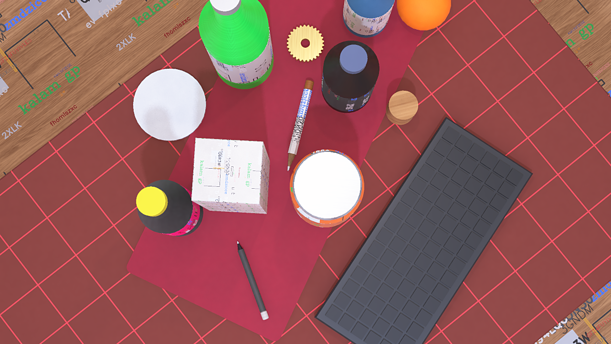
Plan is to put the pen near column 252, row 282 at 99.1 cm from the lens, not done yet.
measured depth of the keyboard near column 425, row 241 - 122 cm
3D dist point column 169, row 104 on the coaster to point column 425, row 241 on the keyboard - 36.5 cm
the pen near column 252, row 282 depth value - 122.2 cm
